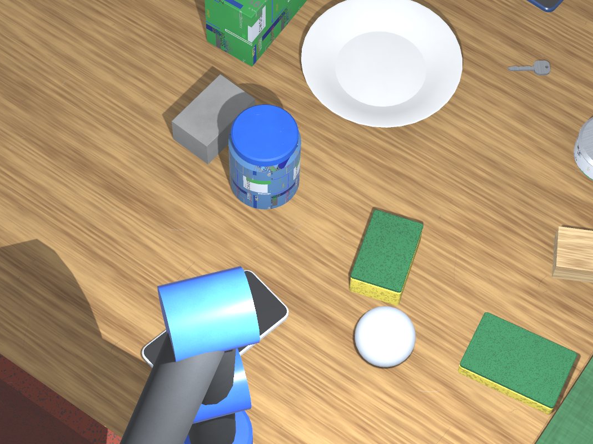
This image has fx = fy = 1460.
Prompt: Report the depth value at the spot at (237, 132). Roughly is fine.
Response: The camera depth at the spot at (237, 132) is 163 centimetres.

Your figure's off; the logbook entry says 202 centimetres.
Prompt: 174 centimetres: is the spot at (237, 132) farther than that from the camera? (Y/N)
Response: Y

